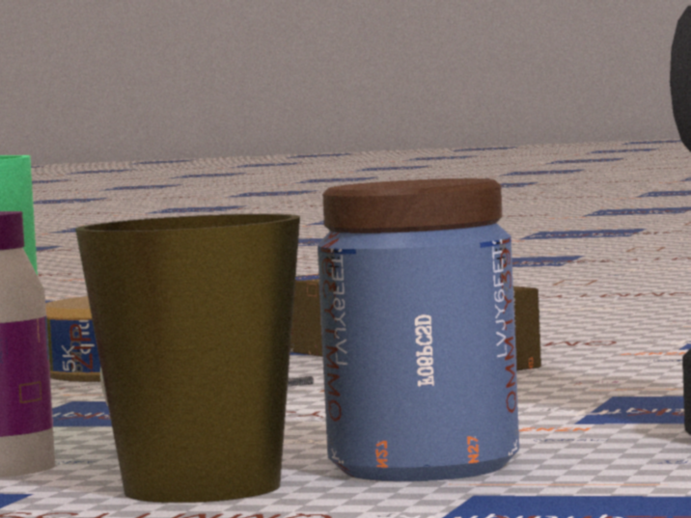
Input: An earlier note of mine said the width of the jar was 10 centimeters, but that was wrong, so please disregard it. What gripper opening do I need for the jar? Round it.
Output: 7 centimeters
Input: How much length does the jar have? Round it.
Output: 10 centimeters
